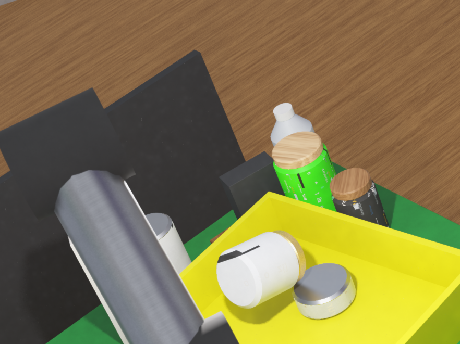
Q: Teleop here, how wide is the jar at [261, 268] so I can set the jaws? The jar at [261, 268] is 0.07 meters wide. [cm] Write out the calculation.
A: Real size = 7.0 cm (given)
There's nothing to calculate: the width is 7.0 cm.
